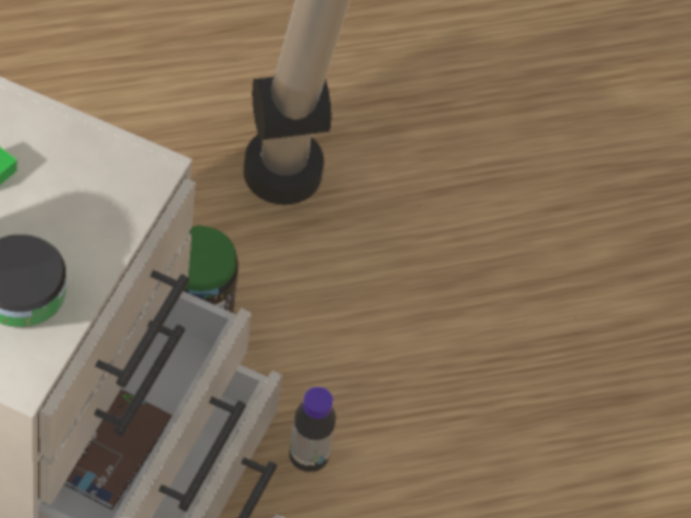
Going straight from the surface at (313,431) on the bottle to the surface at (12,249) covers 1.4 feet.
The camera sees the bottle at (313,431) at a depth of 8.6 feet.
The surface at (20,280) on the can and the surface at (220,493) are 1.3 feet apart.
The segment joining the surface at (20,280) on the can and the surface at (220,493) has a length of 1.3 feet.
